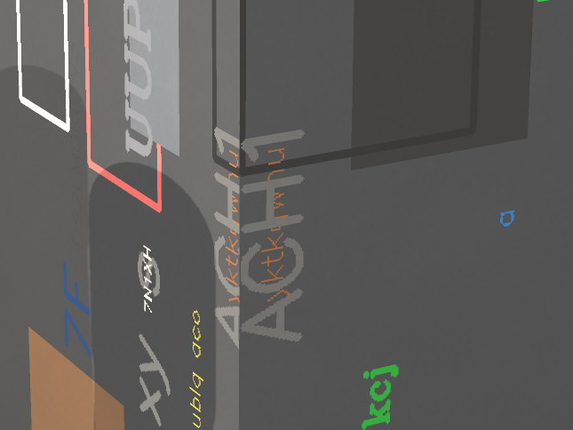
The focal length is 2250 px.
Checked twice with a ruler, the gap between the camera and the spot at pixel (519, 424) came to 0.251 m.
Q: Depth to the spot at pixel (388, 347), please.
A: 0.238 m
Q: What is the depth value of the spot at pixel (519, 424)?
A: 0.251 m
